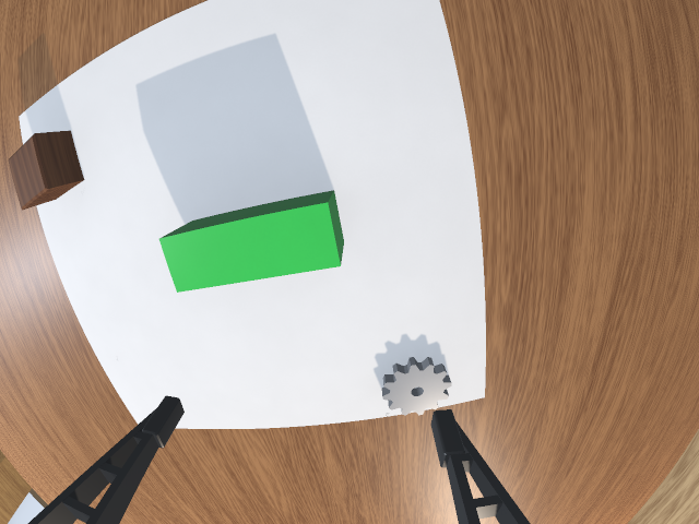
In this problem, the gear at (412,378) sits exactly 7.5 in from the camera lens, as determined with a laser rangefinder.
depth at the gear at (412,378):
7.5 in
